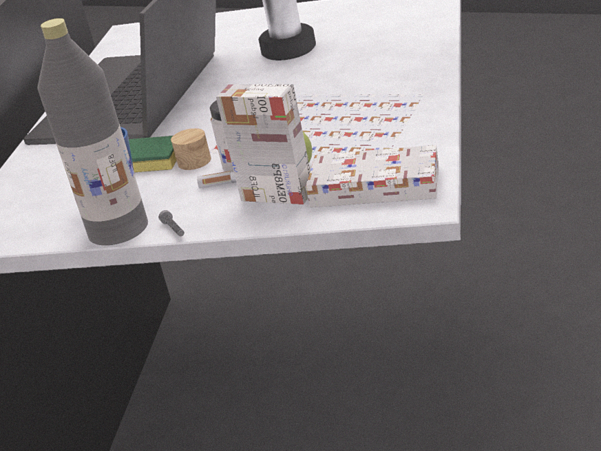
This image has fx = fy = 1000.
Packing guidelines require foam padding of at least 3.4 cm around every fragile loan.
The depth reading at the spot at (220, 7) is 457 cm.
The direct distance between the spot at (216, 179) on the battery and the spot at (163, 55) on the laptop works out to 30 cm.
